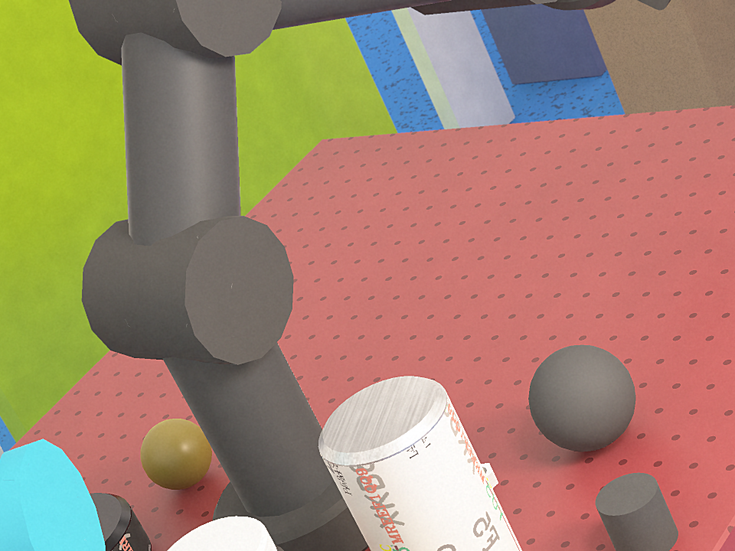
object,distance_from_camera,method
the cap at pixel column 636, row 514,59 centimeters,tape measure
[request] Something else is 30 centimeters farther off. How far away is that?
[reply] 89 centimeters
